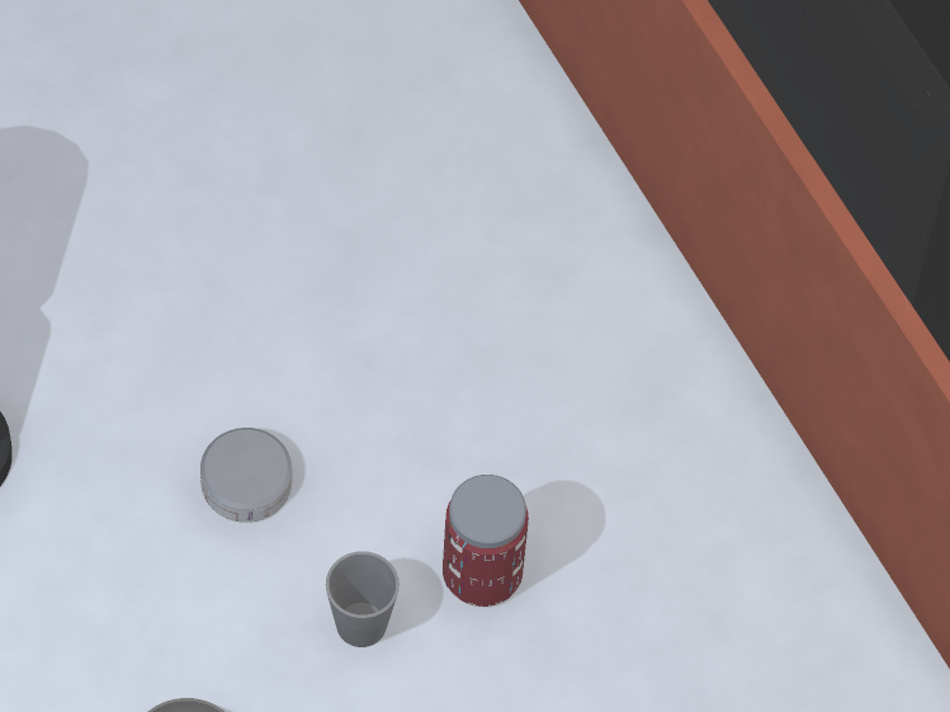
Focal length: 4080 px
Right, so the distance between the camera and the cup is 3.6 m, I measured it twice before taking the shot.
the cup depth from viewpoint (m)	3.6
